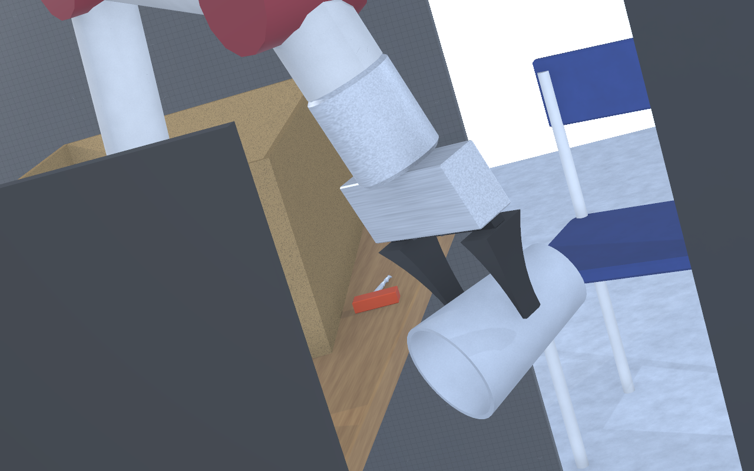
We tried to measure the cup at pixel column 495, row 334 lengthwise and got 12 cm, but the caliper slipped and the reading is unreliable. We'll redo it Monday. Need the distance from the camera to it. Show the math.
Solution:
True size ≈ 12.1 cm
Edge pixels: (435, 391), (552, 248)
Size in the image = √((552 − 435)² + (391 − 248)²) = 185 px
Focal length ≈ 1410 px
Depth = focal length × true size / size in the image = 1410 × 12.1 / 185 = 92.2 cm
